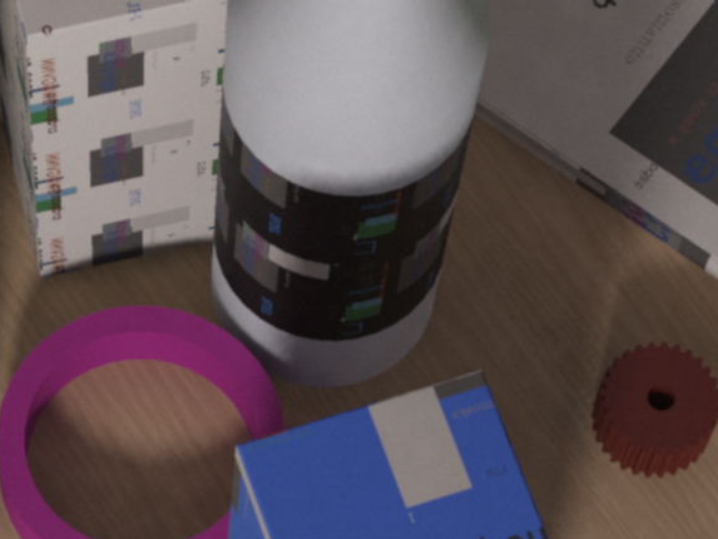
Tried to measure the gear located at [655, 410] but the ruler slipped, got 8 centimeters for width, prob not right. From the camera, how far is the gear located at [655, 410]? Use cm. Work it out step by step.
Physical span ≈ 3.9 cm
Opposite edges: (601, 385), (711, 434)
Apparent span = √((711 - 601)² + (434 - 385)²) = 120 px
Focal length ≈ 3330 px
Depth = focal length · physical span / apparent span = 3330 · 3.9 / 120 = 108.2 cm
